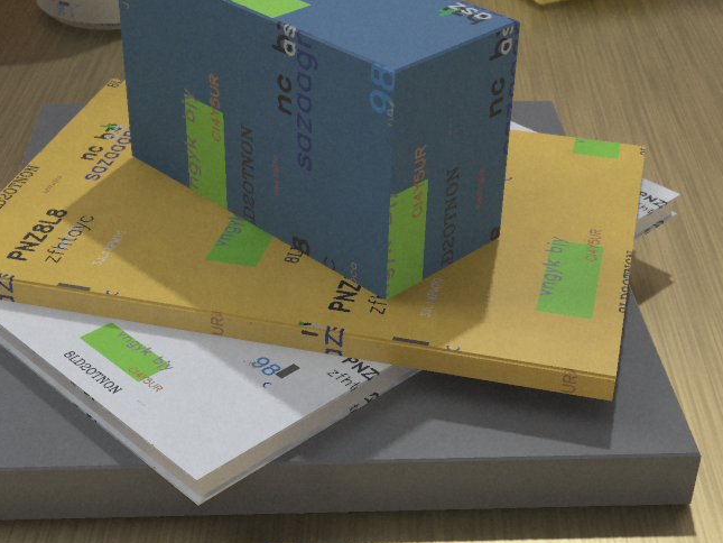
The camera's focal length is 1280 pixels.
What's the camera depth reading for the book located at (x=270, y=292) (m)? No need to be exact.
The camera is separated from the book located at (x=270, y=292) by 0.43 meters.
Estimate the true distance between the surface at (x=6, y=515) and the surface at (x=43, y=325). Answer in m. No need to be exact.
The distance from the surface at (x=6, y=515) to the surface at (x=43, y=325) is 0.07 meters.
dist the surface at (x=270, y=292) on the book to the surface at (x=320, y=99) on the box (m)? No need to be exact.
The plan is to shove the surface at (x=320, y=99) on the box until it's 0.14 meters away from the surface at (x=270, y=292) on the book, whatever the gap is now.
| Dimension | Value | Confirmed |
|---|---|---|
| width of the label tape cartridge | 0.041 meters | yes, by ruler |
Taking depth into account, the surface at (x=270, y=292) on the book and the surface at (x=320, y=99) on the box are 0.07 meters apart.
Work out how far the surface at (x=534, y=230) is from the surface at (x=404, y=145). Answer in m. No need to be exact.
The Euclidean distance from the surface at (x=534, y=230) to the surface at (x=404, y=145) measures 0.09 meters.
